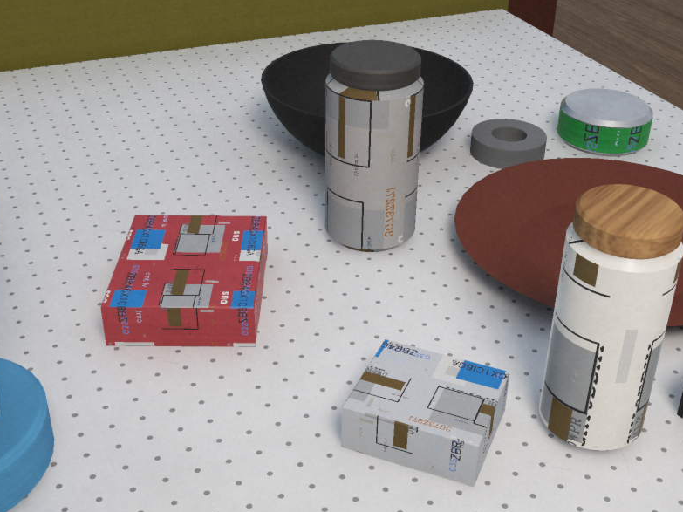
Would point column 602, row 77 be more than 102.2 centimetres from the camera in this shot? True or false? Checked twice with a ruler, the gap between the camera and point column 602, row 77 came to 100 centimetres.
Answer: False
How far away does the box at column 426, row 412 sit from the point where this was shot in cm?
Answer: ~50.9 centimetres
